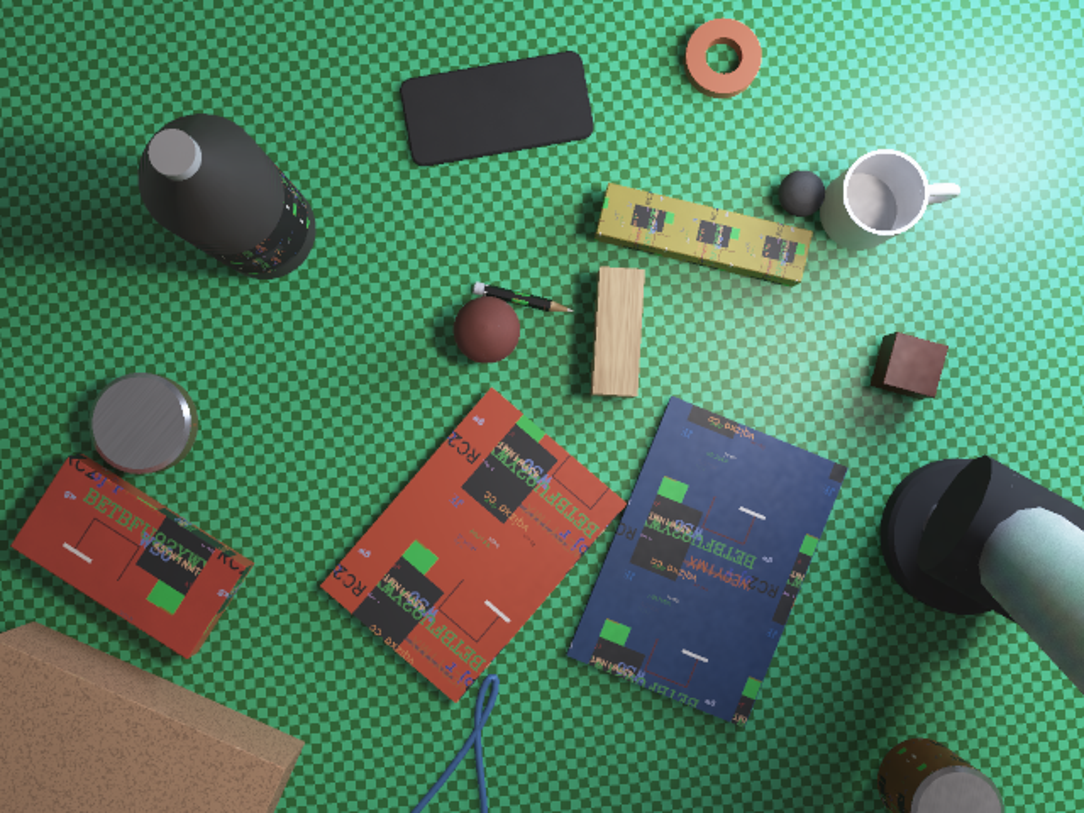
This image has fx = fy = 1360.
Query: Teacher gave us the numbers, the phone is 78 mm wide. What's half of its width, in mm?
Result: 39 mm
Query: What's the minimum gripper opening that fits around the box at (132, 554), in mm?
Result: 96 mm
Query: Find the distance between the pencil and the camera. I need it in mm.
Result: 1171 mm
